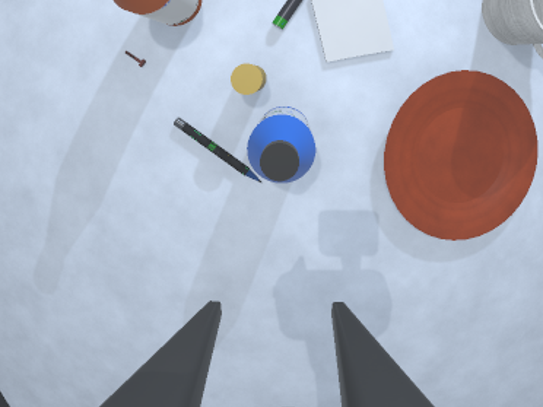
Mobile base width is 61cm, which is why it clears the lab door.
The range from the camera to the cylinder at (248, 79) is 36cm.
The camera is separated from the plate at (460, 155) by 43cm.
